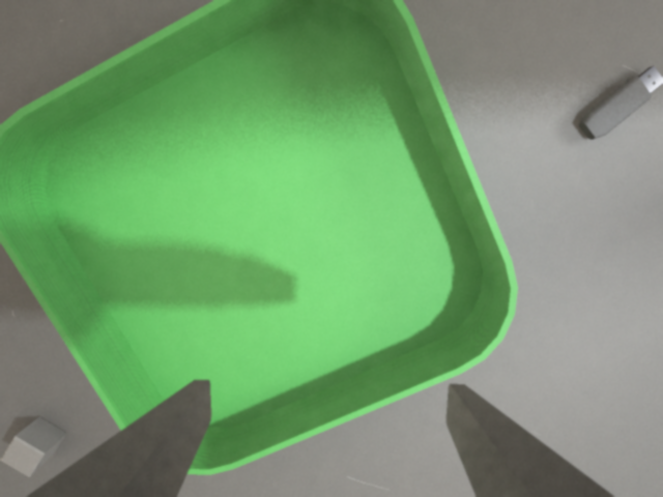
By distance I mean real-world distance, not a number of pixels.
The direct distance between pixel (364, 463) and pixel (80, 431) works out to 0.218 m.
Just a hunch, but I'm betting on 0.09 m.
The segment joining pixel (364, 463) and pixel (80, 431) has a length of 0.218 m.
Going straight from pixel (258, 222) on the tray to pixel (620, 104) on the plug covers 0.236 m.
